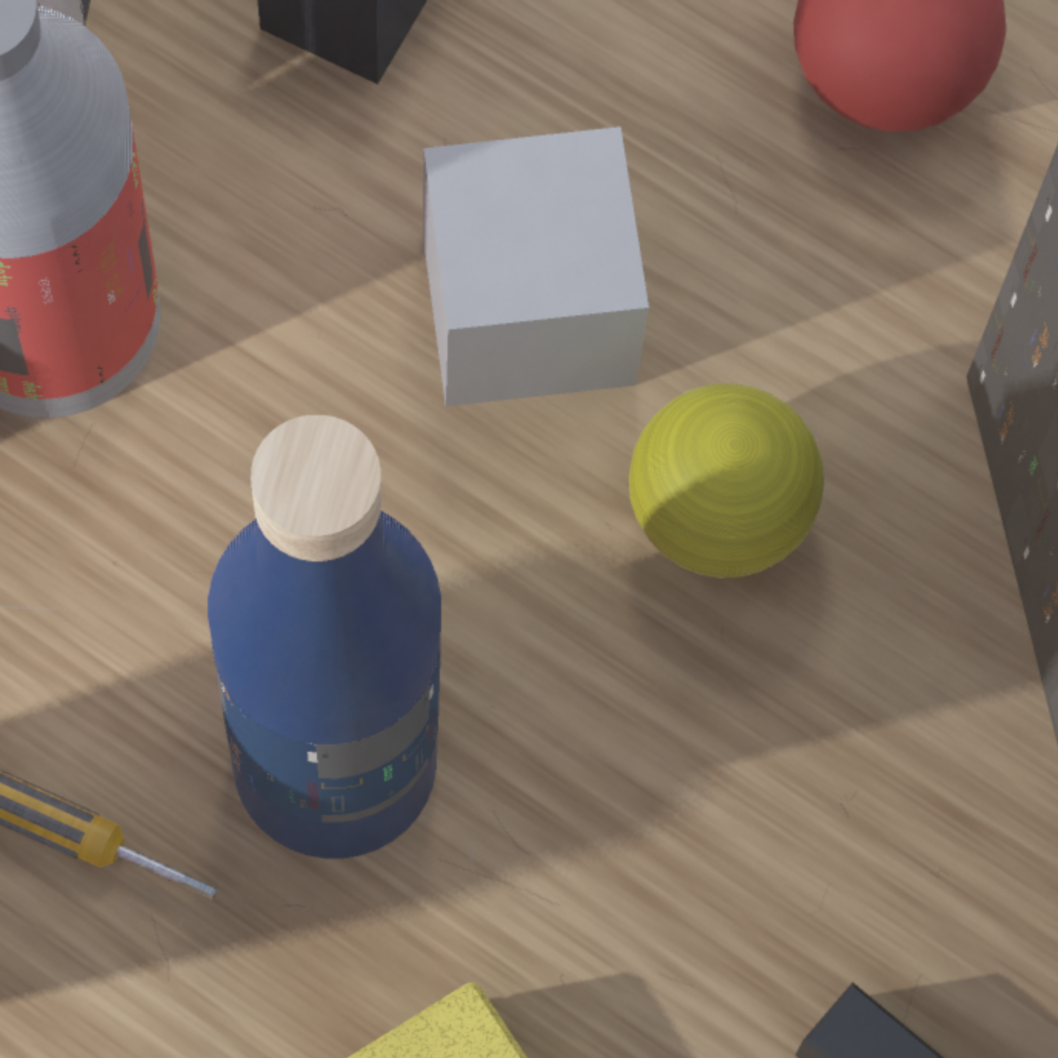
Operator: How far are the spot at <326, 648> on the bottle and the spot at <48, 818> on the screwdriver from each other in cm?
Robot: around 17.2 cm
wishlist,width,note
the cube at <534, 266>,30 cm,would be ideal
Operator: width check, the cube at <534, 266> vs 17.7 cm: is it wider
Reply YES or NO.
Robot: NO
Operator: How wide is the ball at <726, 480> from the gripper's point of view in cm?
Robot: around 5.5 cm
